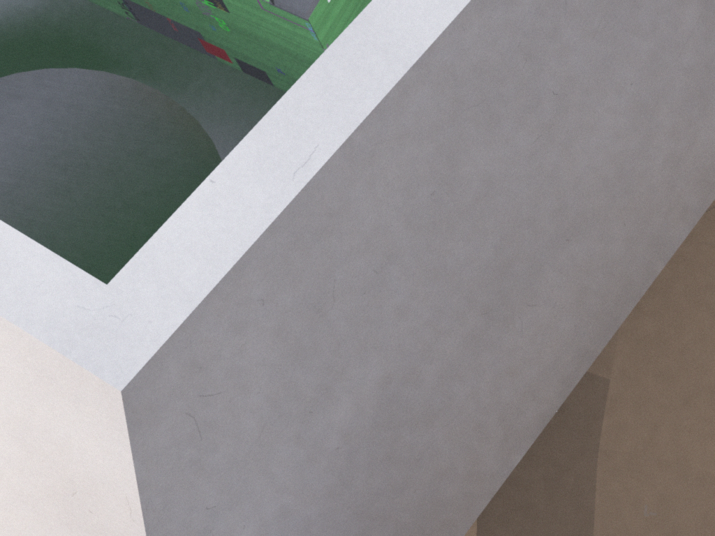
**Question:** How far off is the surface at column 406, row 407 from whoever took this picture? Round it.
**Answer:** 42 cm.

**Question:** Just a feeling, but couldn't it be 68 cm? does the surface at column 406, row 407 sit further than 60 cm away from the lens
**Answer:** No.

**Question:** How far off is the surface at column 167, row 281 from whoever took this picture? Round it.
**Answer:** 30 cm.

